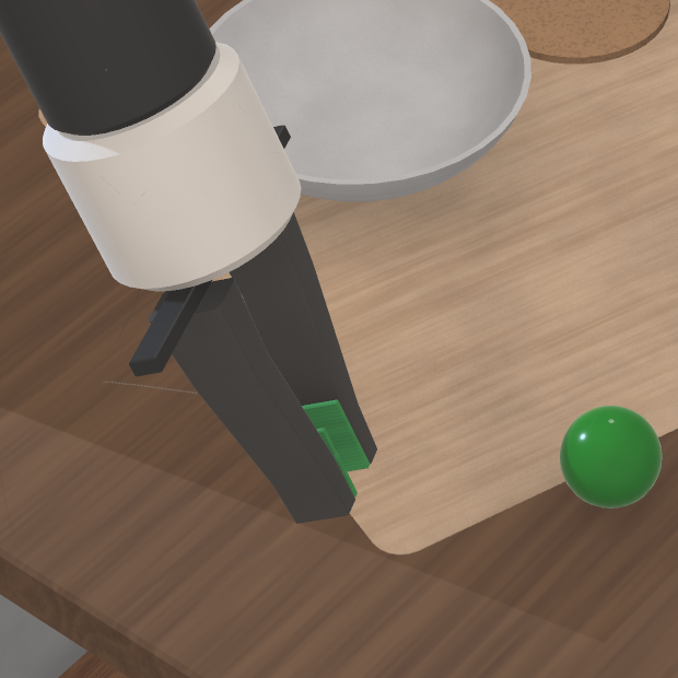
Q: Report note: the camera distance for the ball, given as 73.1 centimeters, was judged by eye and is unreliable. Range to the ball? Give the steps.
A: Actual size ≈ 3.9 cm
Opposite edges: (560, 457), (661, 457)
Size in pixels = 661 - 560 = 101 px
Focal length ≈ 3000 px
Depth = focal length × actual size / size in pixels = 3000 × 3.9 / 101 = 115.8 cm
